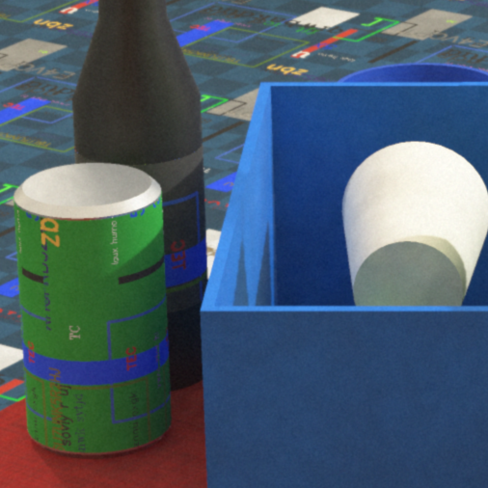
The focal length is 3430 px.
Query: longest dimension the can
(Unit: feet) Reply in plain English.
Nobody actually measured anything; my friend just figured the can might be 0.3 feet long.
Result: The overall length of the can works out to 0.4 feet.
